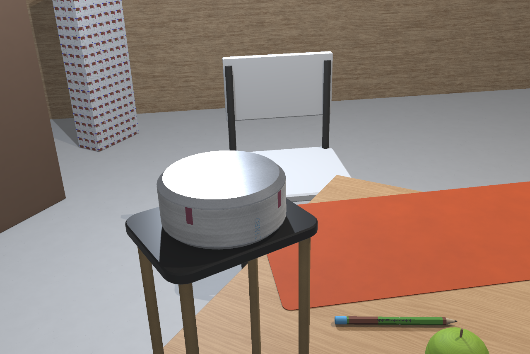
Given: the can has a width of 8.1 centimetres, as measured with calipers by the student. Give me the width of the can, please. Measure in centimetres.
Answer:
The true width of the can is 8.1 centimetres.
